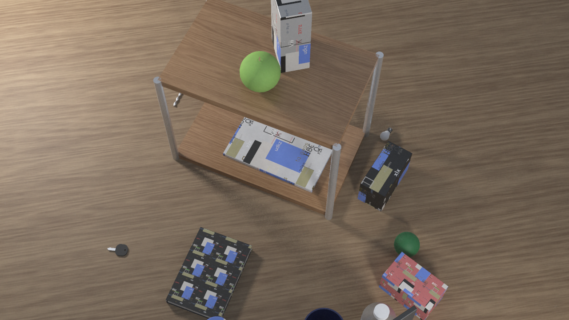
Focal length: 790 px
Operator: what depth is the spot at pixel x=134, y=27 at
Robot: approximately 2.07 m
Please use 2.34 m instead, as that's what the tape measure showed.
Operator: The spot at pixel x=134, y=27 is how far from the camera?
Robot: 2.34 m
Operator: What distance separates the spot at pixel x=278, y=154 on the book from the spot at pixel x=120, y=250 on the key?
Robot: approximately 0.48 m
